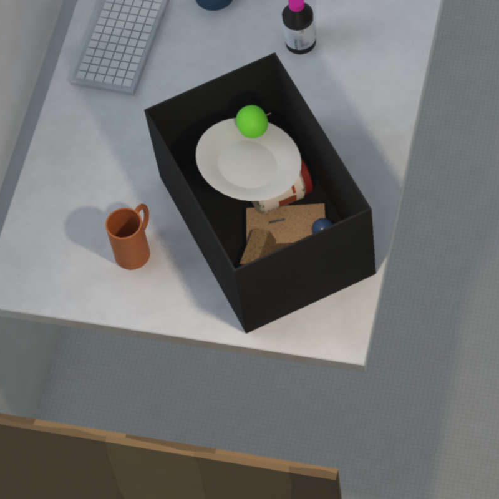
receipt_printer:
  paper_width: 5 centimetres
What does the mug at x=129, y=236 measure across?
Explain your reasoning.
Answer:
Depth ≈ 343.9 cm
Endpoints: (108, 237), (146, 236)
Apparent span = √((146 - 108)² + (237 - 236)²) = 38 px
Focal length ≈ 1920 px
True span = depth · apparent span / focal length = 343.9 · 38 / 1920 = 6.8 cm
